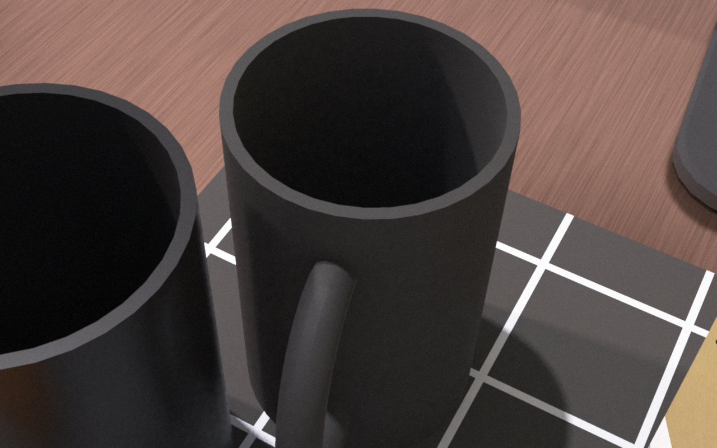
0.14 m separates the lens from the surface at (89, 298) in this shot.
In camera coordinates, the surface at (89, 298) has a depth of 0.14 m.
